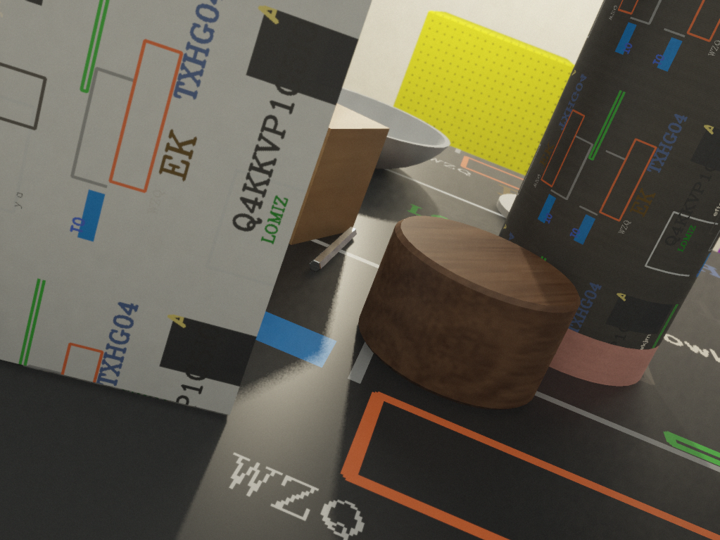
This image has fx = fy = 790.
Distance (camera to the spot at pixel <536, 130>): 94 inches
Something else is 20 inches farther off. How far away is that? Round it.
114 inches

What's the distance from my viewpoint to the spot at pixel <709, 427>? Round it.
10 inches

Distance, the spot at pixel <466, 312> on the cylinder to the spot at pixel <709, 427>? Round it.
4 inches

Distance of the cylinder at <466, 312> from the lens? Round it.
8 inches

